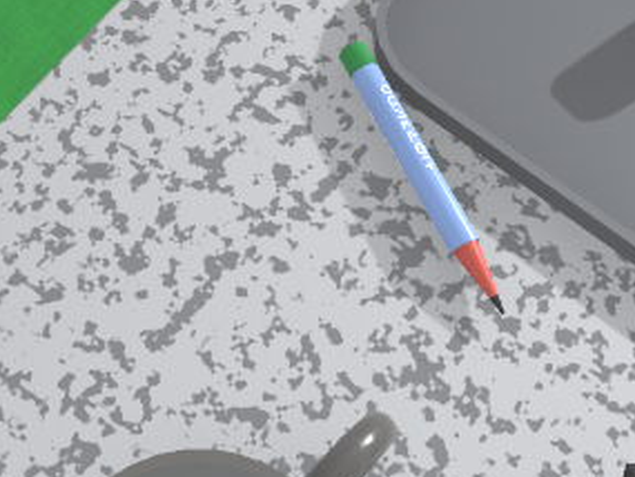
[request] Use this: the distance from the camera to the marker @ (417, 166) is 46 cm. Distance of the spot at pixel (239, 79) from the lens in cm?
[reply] 48.9
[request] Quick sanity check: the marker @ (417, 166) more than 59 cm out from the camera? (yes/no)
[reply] No.
